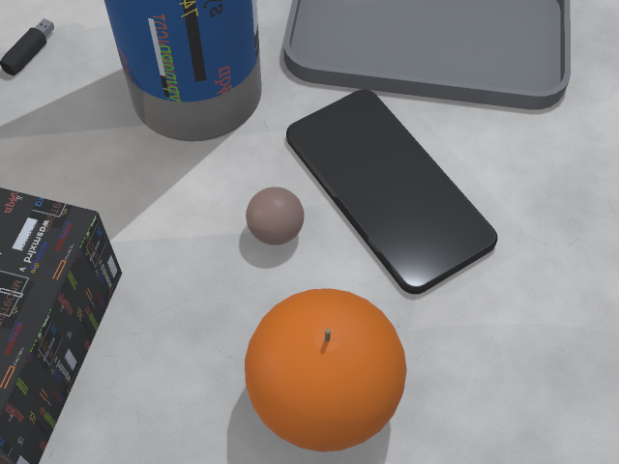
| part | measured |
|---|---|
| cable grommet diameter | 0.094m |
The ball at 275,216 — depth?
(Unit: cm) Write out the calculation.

Actual size ~ 3.4 cm
Edge pixels: (254, 195), (295, 236)
Size in the image = sqrt((295 - 254)**2 + (236 - 195)**2) = 58 px
Focal length ~ 840 px
Distance from the camera = focal length * actual size / size in the image = 840 * 3.4 / 58 = 49.2 cm
